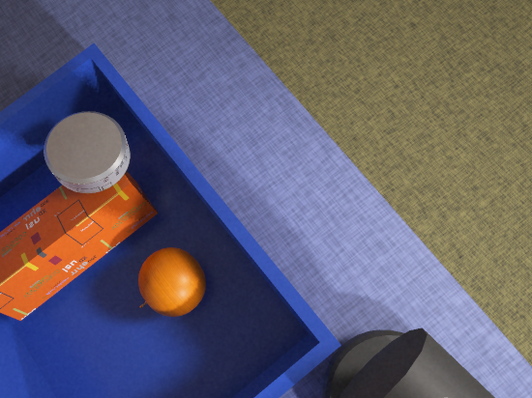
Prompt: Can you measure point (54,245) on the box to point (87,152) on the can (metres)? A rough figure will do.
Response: 0.11 metres.

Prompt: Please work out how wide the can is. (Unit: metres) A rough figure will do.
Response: 0.08 metres.

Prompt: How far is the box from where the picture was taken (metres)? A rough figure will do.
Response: 0.48 metres.

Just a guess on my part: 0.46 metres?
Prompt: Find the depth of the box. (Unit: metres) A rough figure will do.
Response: 0.48 metres.

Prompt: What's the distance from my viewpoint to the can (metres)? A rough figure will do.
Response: 0.46 metres.

